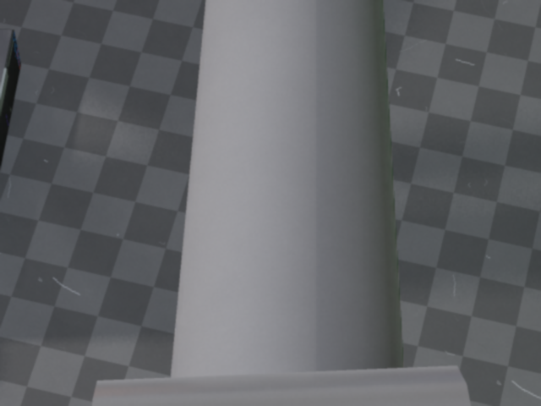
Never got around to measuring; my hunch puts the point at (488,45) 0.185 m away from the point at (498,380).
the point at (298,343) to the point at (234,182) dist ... 0.065 m
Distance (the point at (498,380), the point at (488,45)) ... 0.169 m
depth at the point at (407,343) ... 0.812 m
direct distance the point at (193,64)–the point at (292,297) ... 0.481 m
